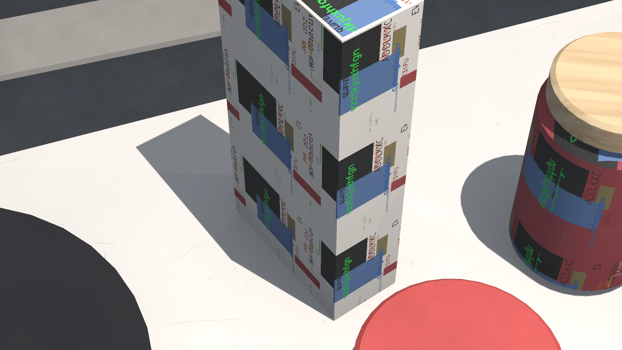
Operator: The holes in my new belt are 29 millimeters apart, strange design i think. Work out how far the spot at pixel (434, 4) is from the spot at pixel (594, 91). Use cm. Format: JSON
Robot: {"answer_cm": 162.6}
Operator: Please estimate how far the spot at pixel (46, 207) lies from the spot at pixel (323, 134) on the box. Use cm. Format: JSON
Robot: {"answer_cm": 19.3}
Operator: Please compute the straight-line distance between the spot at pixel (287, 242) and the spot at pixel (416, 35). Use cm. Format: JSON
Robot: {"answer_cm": 14.7}
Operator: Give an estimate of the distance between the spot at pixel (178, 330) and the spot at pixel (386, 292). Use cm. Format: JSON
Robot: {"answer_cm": 10}
